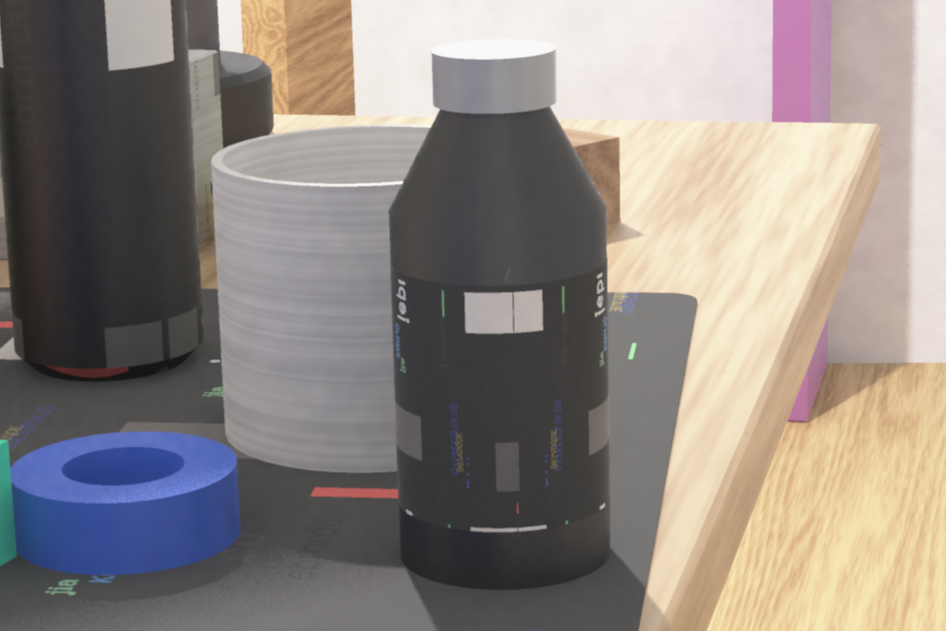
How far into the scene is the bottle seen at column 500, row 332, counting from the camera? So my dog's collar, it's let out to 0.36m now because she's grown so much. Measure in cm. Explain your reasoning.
Physical span ≈ 5.2 cm
Endpoints: (392, 316), (607, 312)
Span in pixels = sqrt((607 - 392)^2 + (316 - 312)^2) = 215 px
Focal length ≈ 2540 px
Distance from the camera = focal length * physical span / span in pixels = 2540 * 5.2 / 215 = 61.4 cm
